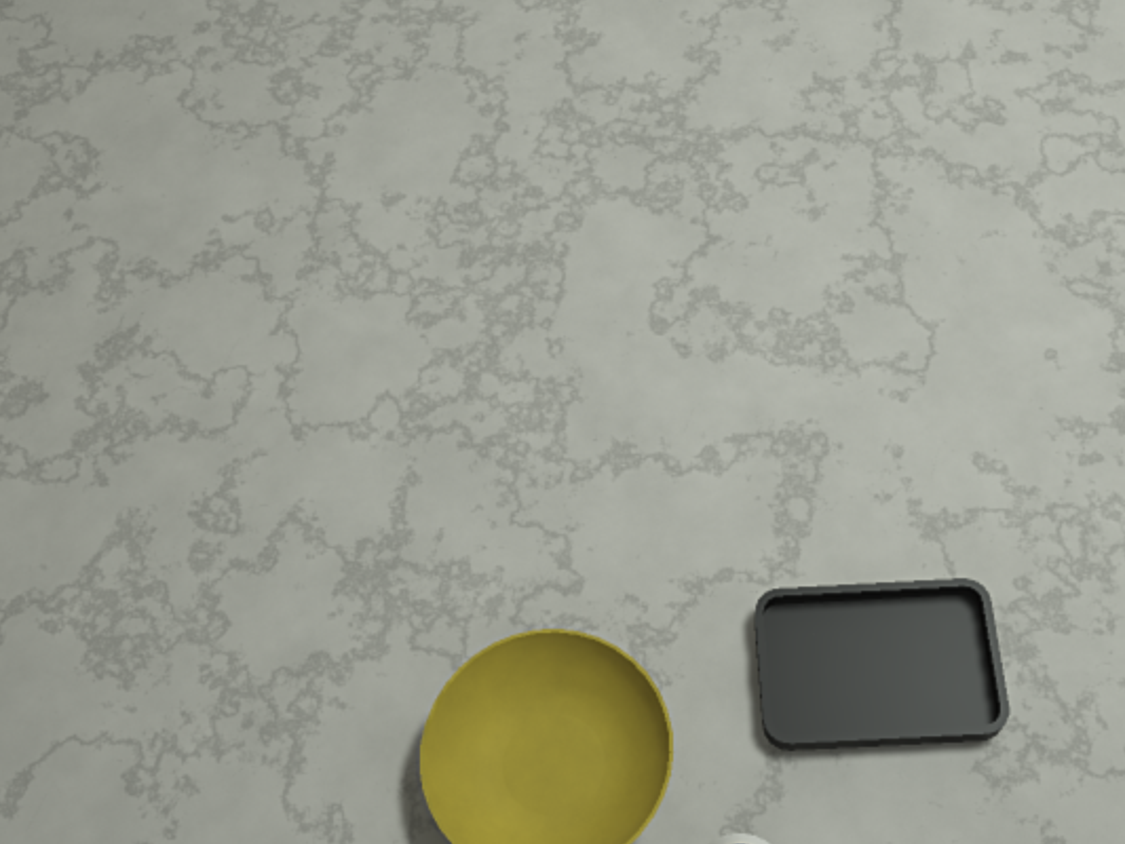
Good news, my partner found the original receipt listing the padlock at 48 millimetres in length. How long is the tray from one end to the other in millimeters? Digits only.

182

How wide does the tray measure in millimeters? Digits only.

128

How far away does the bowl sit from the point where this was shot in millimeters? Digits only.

932

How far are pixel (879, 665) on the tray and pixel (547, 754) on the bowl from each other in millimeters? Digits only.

262

